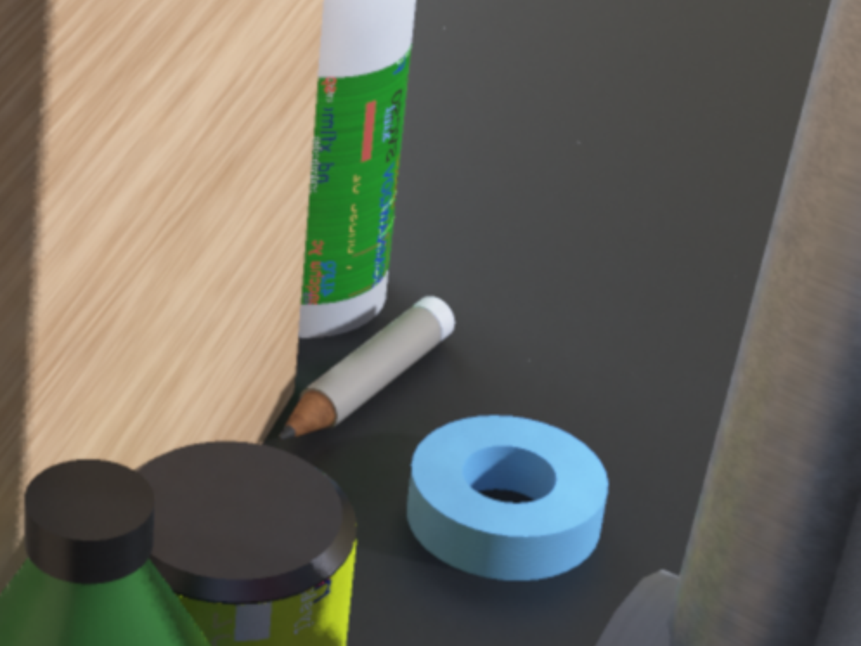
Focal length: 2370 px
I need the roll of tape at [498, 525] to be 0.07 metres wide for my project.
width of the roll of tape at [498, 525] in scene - 0.064 metres
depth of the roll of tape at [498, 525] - 0.784 metres
